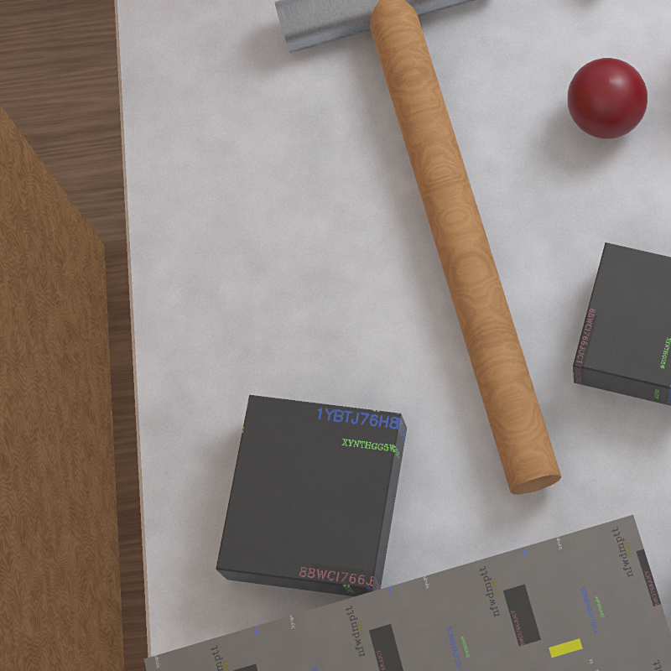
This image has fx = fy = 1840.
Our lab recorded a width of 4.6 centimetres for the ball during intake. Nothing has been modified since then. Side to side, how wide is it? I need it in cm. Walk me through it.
Actual span = 4.6 cm (given)
So the width is 4.6 cm.
